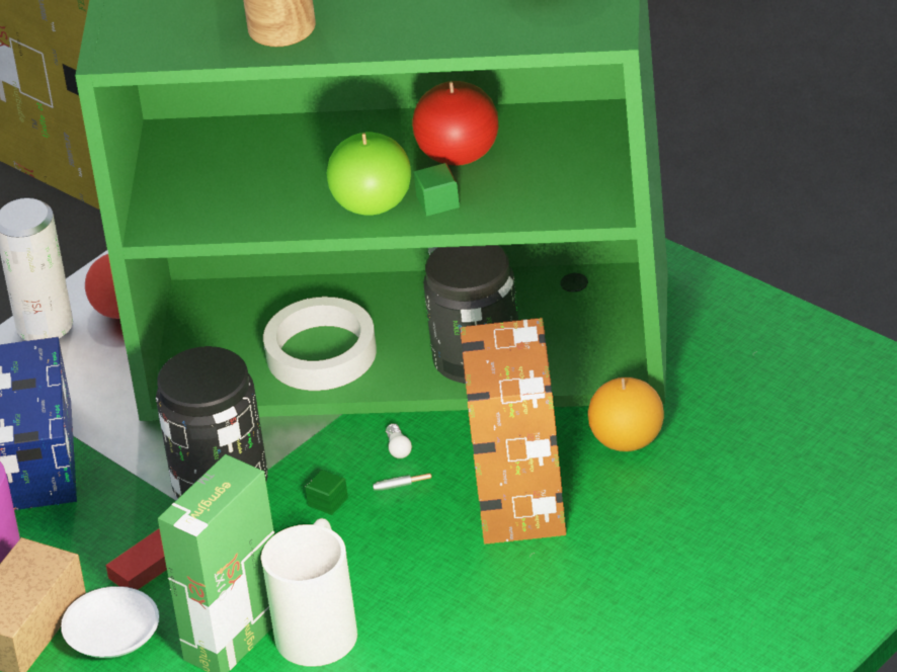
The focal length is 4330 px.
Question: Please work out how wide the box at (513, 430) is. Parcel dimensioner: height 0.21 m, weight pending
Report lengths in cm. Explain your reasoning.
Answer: Distance ≈ 359.0 cm
Endpoints: (472, 435), (554, 426)
Apparent span = √((554 − 472)² + (435 − 426)²) = 82 px
Actual span = distance × apparent span ÷ focal length = 359.0 × 82 ÷ 4330 = 6.8 cm
